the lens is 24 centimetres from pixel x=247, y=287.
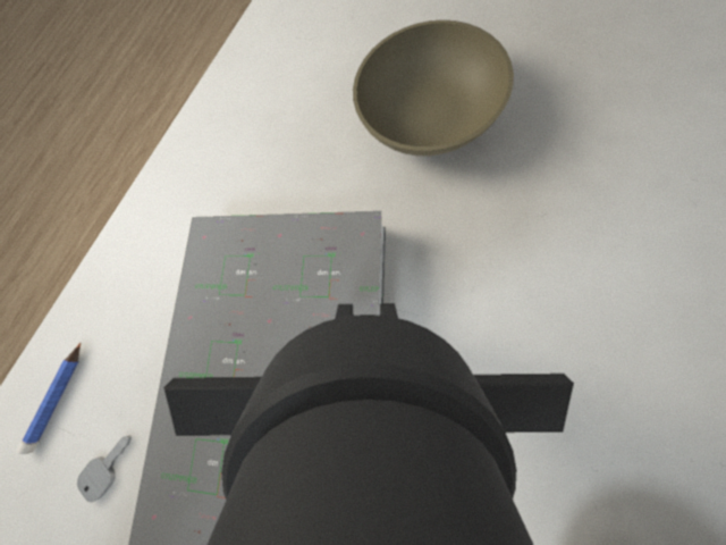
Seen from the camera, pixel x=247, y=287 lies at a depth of 24 centimetres.
